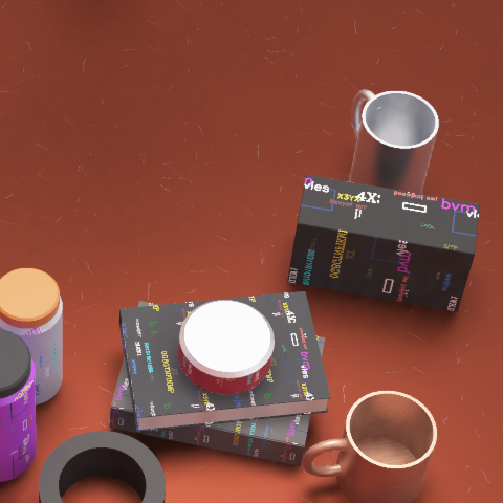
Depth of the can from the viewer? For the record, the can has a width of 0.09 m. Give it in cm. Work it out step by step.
Real size ≈ 9.0 cm (given)
Edge pixels: (178, 347), (272, 347)
Size in pixels = 272 − 178 = 94 px
Focal length ≈ 1810 px
Distance = focal length × real size / size in pixels = 1810 × 9.0 / 94 = 173.3 cm
